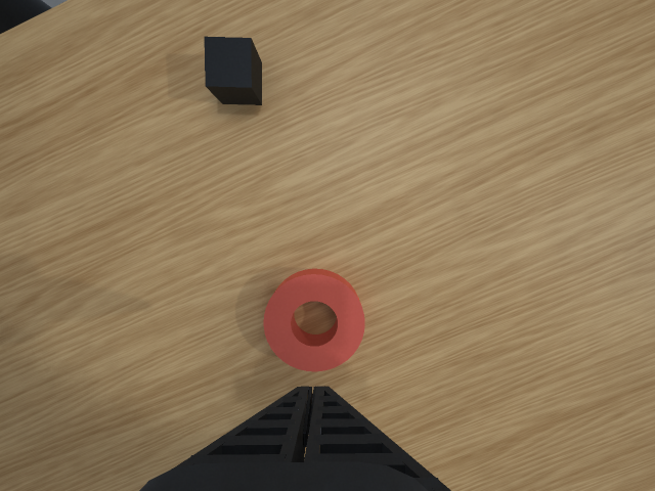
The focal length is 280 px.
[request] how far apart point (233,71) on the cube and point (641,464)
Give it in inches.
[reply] 16.4
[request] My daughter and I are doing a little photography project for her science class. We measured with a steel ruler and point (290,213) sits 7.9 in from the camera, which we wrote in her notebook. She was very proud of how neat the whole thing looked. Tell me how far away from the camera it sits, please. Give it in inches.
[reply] 7.9
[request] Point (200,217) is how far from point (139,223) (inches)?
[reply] 1.7
